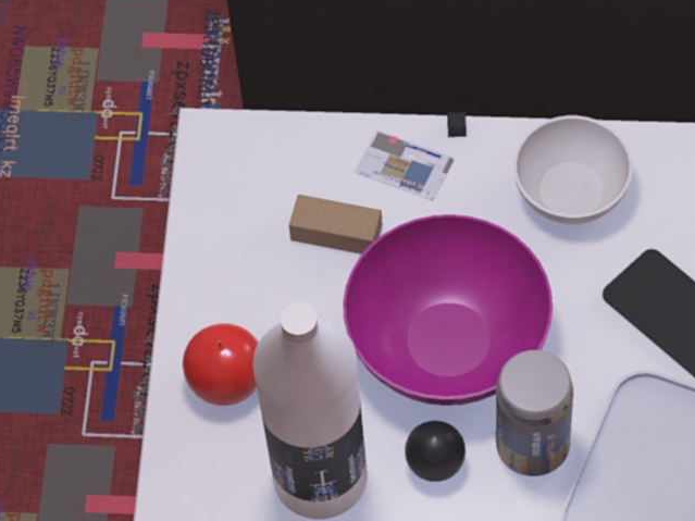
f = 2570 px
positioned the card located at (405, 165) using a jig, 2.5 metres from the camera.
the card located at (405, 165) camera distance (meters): 2.5
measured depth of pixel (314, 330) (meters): 2.1
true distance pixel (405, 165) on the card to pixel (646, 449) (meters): 0.4
